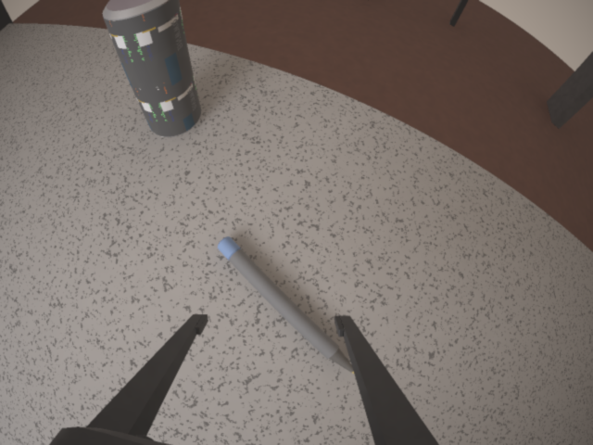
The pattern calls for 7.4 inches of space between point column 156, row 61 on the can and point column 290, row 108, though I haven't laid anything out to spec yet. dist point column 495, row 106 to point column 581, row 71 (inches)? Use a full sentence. The straight-line distance between point column 495, row 106 and point column 581, row 71 is 41.3 inches.
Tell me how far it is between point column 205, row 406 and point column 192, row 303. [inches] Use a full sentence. The vector from point column 205, row 406 to point column 192, row 303 has a length of 3 inches.
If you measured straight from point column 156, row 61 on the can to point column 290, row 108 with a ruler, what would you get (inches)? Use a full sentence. The vector from point column 156, row 61 on the can to point column 290, row 108 has a length of 5.5 inches.
